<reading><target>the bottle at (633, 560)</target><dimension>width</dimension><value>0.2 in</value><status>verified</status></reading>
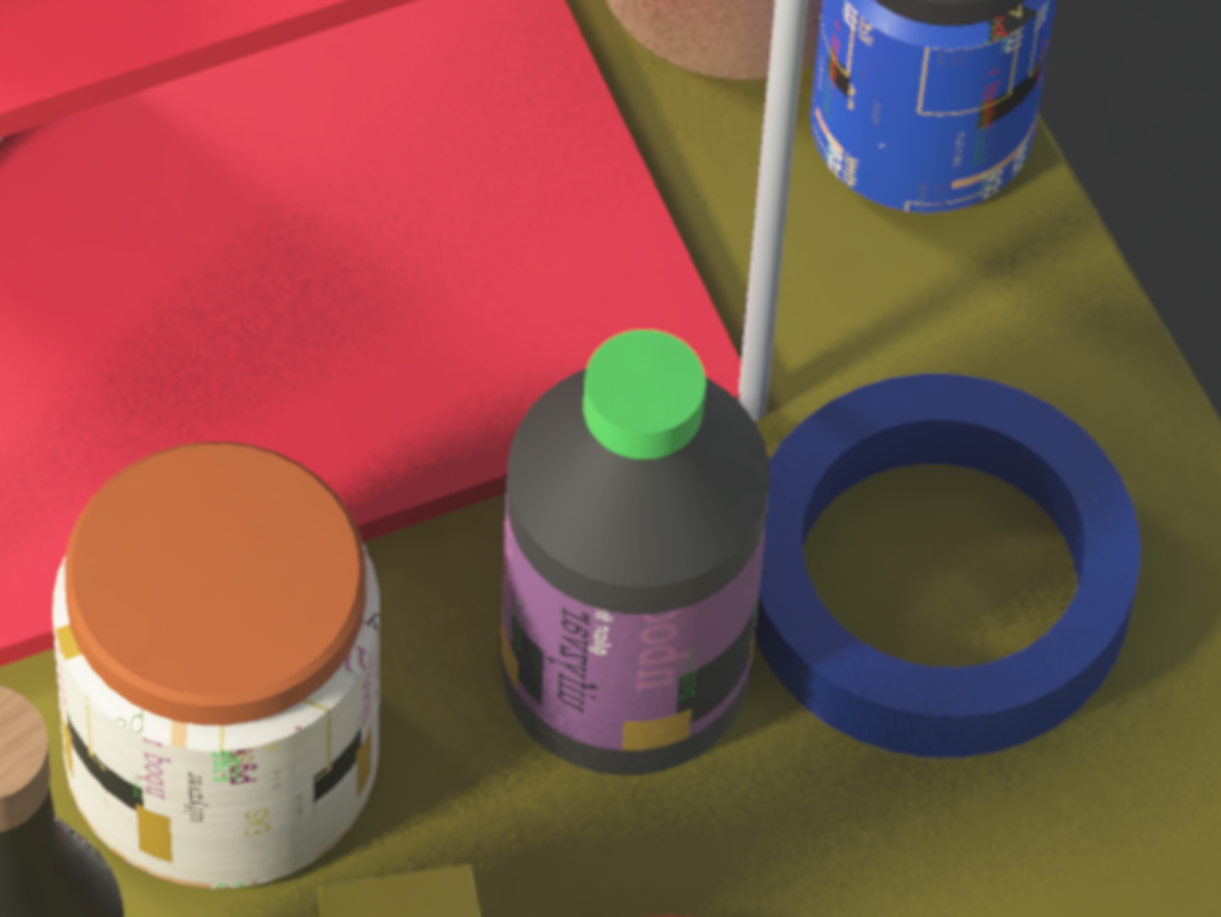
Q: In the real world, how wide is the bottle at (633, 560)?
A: I think there's been a mix-up: it looks like 0.2 ft, not 0.2 in.
